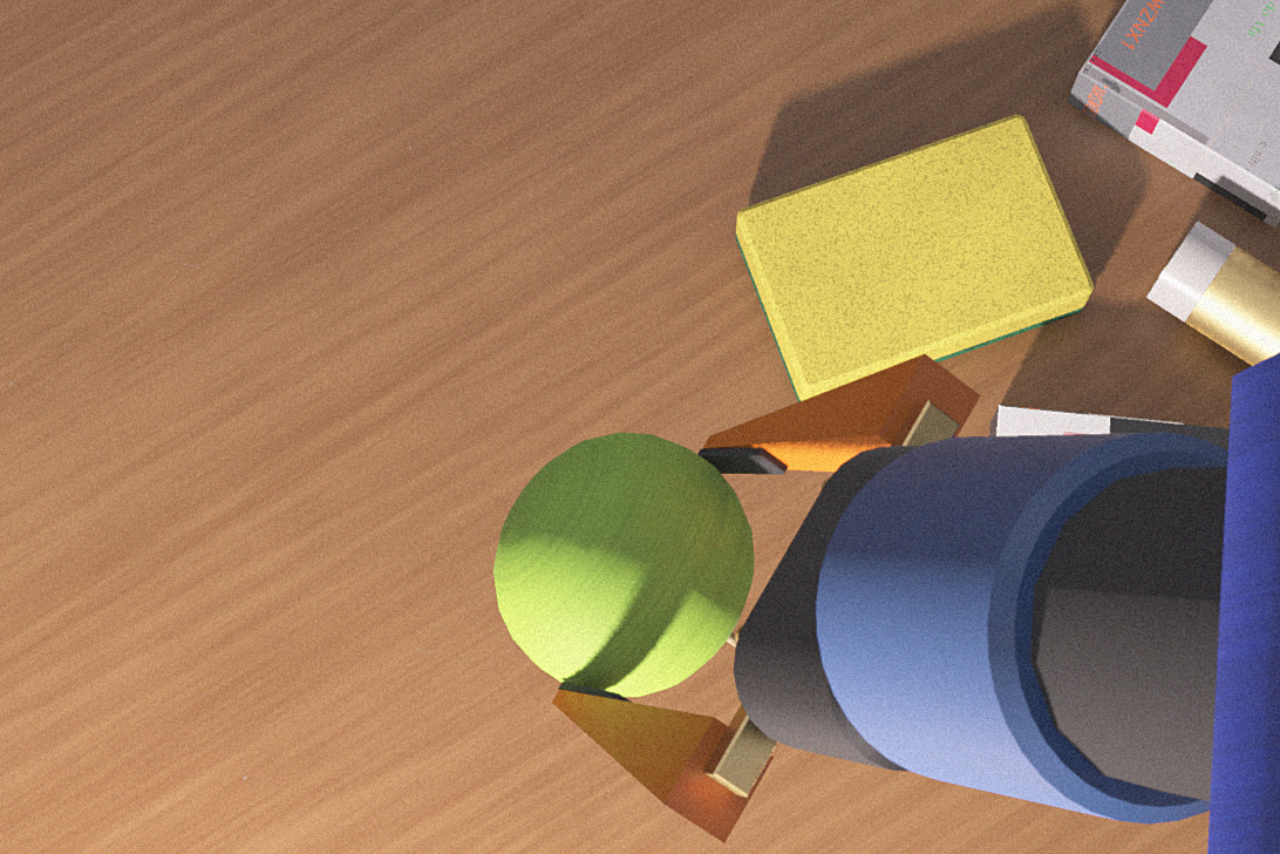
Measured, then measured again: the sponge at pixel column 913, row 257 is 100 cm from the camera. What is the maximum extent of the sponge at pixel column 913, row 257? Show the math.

Distance ~ 100.0 cm (from the question)
Endpoints: (763, 311), (1061, 209)
Size in the image = sqrt((1061 - 763)**2 + (311 - 209)**2) = 315 px
Focal length ~ 2630 px
Real size = distance * size in the image / focal length = 100.0 * 315 / 2630 = 12.0 cm
